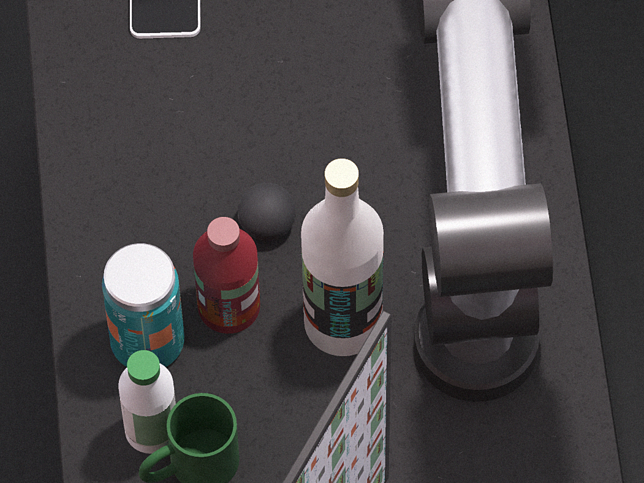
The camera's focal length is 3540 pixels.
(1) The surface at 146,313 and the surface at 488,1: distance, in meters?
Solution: Close to 0.43 m.
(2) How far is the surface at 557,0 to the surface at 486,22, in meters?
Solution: Straight line: 1.12 m.
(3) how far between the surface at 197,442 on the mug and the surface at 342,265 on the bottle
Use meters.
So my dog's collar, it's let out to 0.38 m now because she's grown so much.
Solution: About 0.25 m apart.
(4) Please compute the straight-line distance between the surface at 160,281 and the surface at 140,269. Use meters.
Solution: That's roughly 0.02 m.
